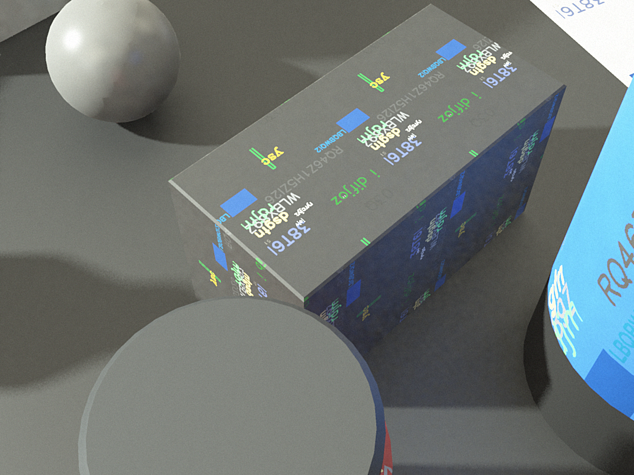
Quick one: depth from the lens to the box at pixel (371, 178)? Roughly 9.9 inches
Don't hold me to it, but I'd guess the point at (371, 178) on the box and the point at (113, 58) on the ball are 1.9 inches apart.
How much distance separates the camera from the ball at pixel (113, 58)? Roughly 12.7 inches
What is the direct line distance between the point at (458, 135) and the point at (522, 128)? Roughly 1 inch
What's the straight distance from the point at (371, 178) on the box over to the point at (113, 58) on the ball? Roughly 5.2 inches
